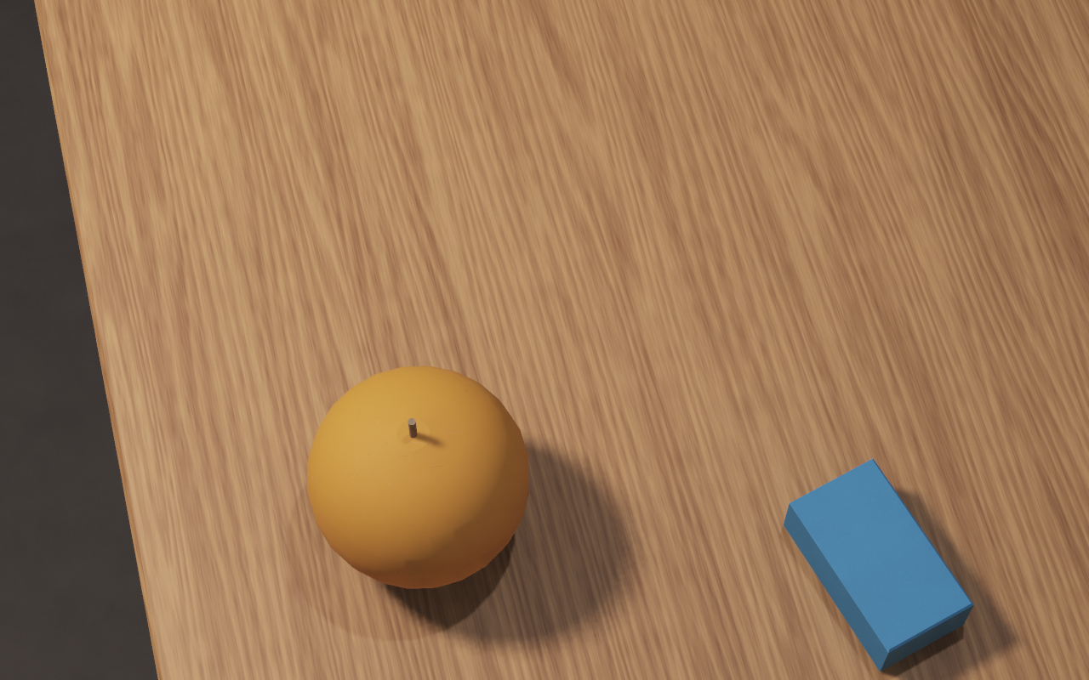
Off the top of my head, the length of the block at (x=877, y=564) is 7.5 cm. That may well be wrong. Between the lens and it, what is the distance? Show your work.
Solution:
True size ~ 6.4 cm
Endpoints: (825, 484), (930, 643)
Size in the image = sqrt((930 - 825)**2 + (643 - 484)**2) = 191 px
Focal length ~ 2170 px
Depth = focal length * true size / size in the image = 2170 * 6.4 / 191 = 72.7 cm
